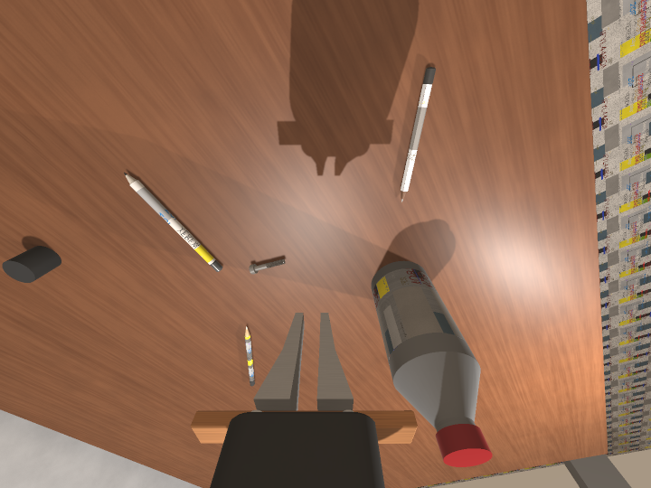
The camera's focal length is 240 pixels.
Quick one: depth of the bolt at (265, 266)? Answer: 0.276 m
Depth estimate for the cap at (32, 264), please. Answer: 0.256 m
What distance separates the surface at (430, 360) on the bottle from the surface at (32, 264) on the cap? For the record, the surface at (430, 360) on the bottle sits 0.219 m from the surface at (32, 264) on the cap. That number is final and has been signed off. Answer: 0.219 m
